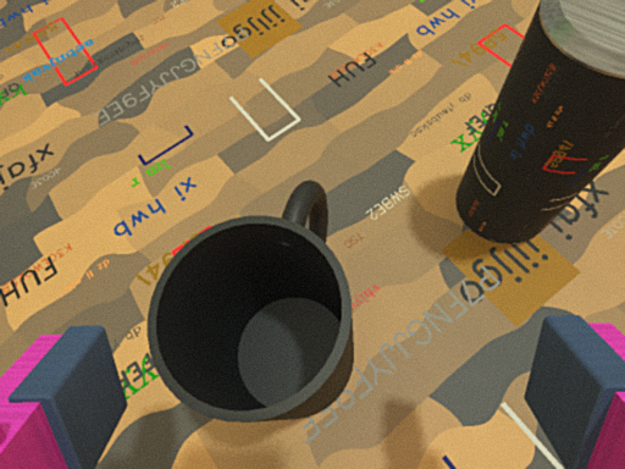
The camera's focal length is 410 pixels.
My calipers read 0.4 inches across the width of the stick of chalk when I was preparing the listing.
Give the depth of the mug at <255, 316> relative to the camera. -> 9 inches
